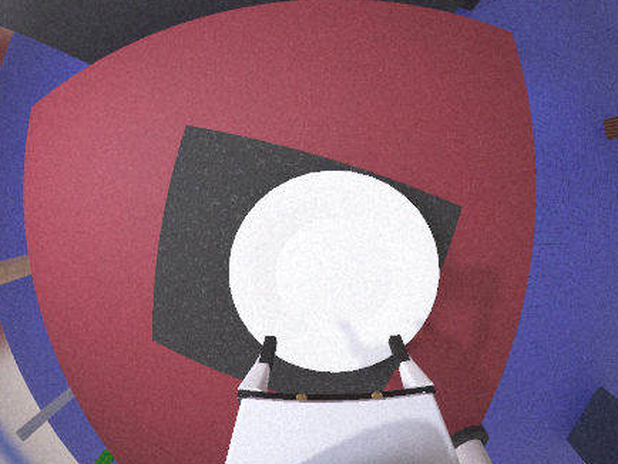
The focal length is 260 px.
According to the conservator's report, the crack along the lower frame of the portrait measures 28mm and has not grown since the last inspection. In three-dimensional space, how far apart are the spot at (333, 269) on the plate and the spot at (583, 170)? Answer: roughly 1618mm
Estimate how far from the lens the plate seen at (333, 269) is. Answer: Approximately 260mm.
